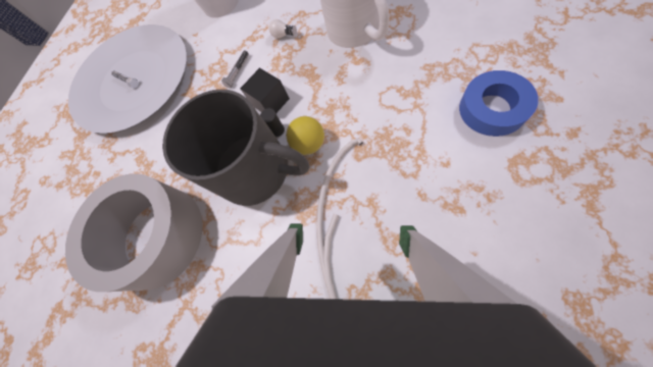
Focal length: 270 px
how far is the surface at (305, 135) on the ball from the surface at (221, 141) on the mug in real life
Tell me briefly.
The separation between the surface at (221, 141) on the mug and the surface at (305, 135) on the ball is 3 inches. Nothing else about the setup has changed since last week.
It's 3 inches.
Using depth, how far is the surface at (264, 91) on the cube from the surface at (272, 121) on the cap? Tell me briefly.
I get 1.1 inches.
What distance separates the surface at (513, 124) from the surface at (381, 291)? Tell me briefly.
It comes to 5.7 inches.
